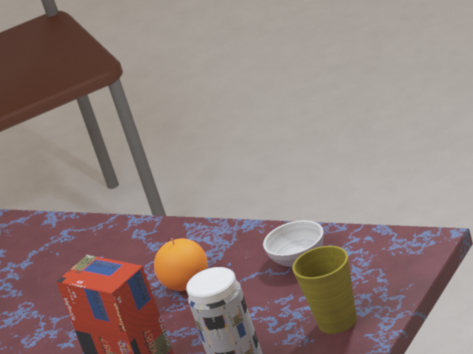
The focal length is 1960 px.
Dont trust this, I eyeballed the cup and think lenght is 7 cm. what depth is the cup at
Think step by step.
Real size ≈ 11.5 cm
Edges: (318, 247), (330, 333)
Apparent size = sqrt((330 - 318)^2 + (333 - 247)^2) = 87 px
Depth = focal length * real size / apparent size = 1960 * 11.5 / 87 = 259.1 cm
